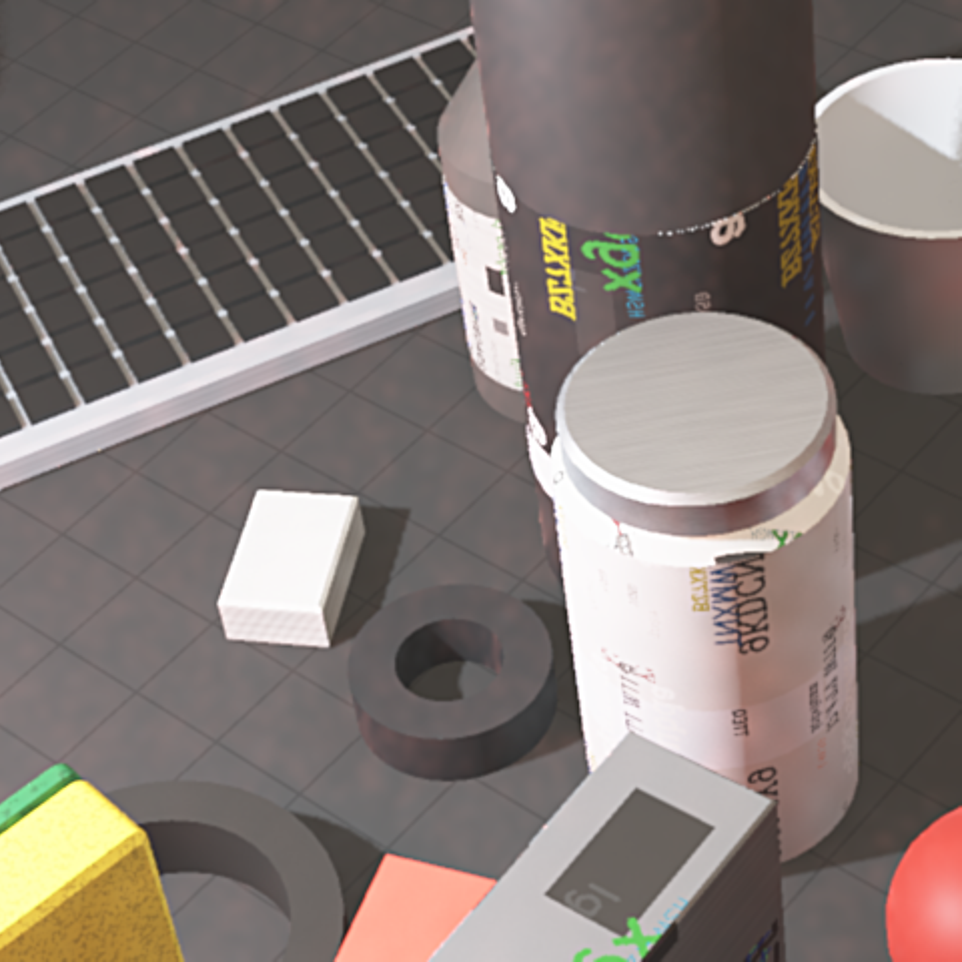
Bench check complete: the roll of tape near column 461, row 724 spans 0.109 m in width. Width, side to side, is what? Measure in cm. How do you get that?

True size = 10.9 cm (as stated)
No estimate is needed, so the answer is 10.9 cm.
